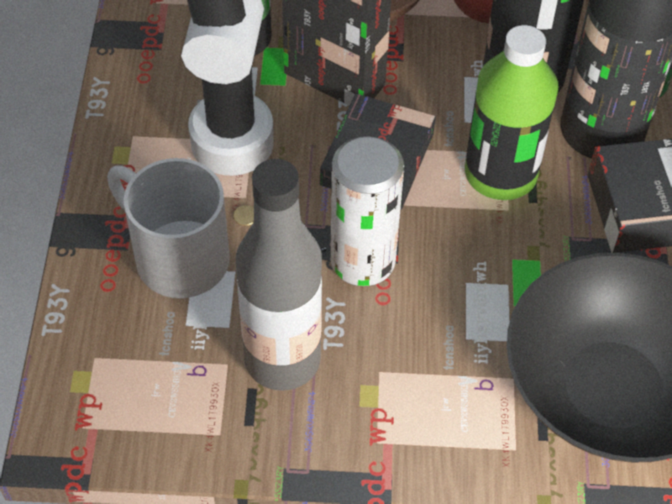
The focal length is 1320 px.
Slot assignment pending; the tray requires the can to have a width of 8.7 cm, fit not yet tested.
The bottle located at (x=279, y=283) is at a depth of 89.9 cm.
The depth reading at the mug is 108.9 cm.
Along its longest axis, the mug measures 11.2 cm.
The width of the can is 5.2 cm.
